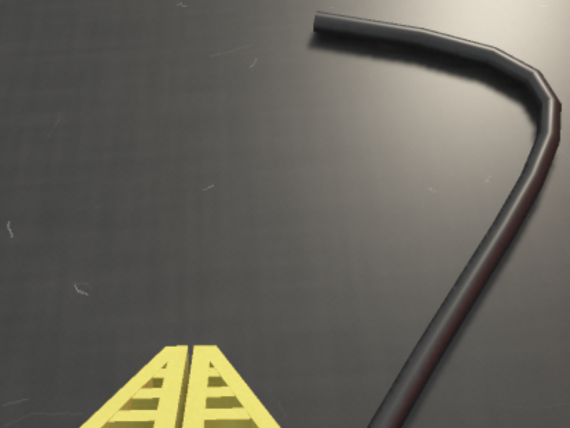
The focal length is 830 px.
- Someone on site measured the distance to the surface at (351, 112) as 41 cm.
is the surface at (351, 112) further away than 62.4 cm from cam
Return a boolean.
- False
